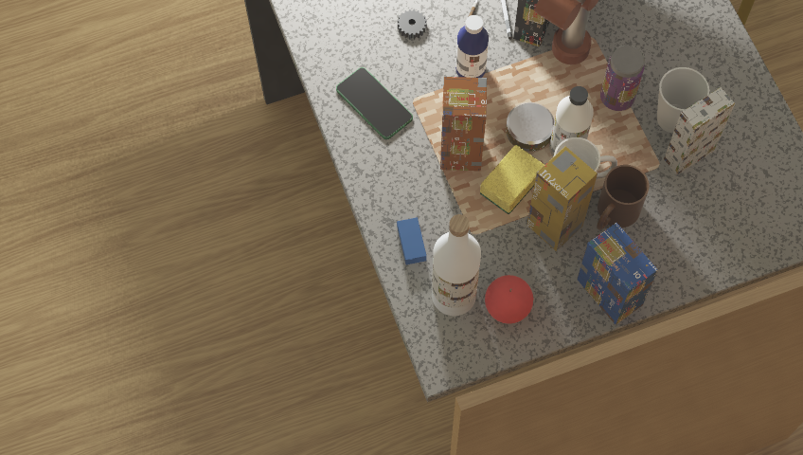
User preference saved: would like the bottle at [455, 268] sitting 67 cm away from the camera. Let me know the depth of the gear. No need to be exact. 255 cm
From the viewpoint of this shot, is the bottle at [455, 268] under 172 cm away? no
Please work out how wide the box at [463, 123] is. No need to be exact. 7 cm
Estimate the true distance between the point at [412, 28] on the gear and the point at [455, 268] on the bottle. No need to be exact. 58 cm
